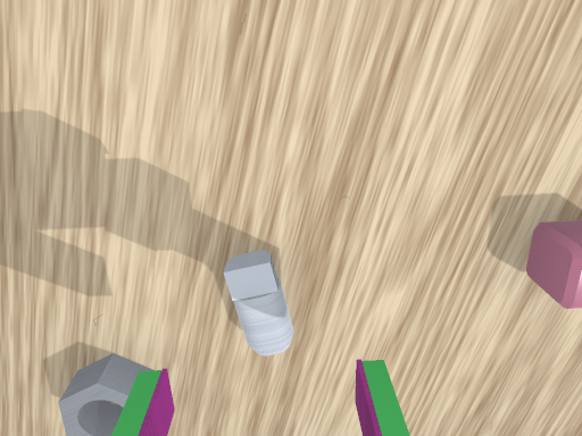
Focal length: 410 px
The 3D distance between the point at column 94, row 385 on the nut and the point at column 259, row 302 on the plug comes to 8.6 centimetres.
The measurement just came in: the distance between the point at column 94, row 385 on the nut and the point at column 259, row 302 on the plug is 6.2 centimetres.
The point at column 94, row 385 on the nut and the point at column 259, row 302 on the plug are 6.2 centimetres apart.
